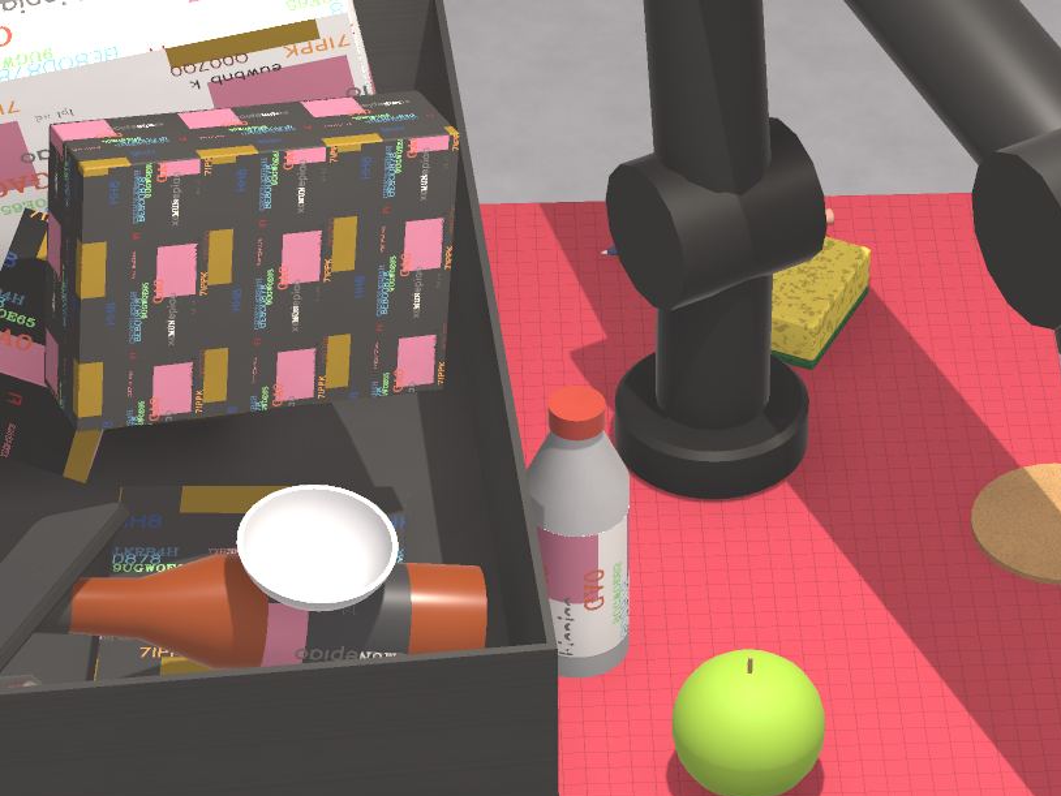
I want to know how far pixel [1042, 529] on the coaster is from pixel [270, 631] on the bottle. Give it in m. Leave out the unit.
0.47
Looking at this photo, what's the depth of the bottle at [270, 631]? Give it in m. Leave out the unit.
2.31
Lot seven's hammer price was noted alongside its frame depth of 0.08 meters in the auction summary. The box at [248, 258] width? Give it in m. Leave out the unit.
0.21
